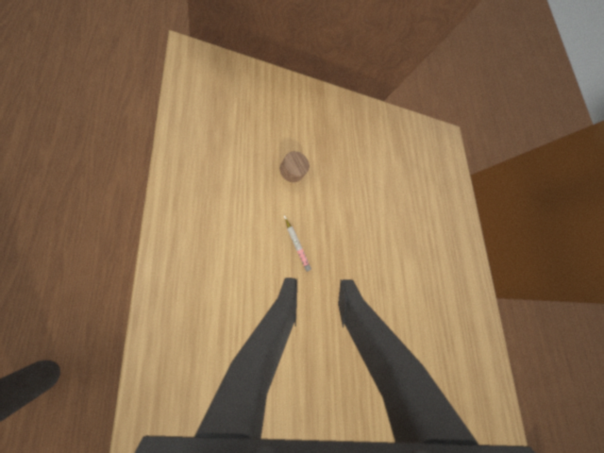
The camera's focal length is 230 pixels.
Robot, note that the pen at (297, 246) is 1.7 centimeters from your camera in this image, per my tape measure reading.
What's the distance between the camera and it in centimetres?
That 1.7 centimeters doesn't fit this picture. I'd estimate 34.8 centimeters.
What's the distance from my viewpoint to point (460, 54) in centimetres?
About 207.2 centimeters
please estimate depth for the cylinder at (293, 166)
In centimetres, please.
About 35.6 centimeters
